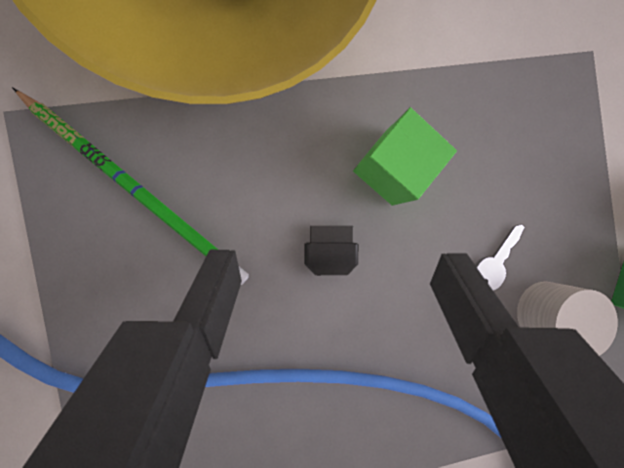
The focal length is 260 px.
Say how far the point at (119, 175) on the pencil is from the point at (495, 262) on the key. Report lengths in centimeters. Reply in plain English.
Around 21.6 centimetres.
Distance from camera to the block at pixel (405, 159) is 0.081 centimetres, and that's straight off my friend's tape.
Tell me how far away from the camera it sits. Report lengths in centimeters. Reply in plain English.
That 0.081 centimetres doesn't fit this picture. I'd estimate 12.3 centimetres.
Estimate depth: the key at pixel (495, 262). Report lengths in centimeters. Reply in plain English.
15.9 centimetres or so.
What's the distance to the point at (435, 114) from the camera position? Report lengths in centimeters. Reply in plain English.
It's about 15.7 centimetres away.
